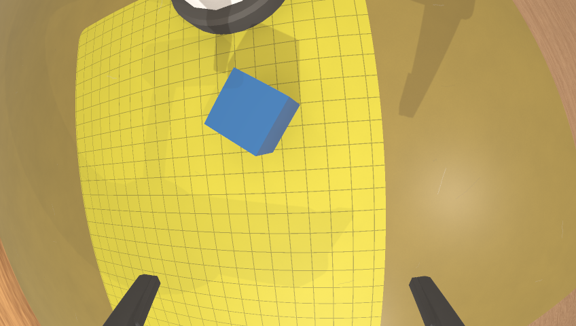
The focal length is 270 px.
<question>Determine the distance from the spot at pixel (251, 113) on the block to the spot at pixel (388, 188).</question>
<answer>~93 millimetres</answer>
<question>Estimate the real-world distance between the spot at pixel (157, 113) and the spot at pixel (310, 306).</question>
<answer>~183 millimetres</answer>
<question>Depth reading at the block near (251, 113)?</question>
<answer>~135 millimetres</answer>
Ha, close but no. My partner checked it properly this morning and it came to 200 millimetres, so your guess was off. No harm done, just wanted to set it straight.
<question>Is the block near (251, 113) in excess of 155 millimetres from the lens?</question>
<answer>yes</answer>
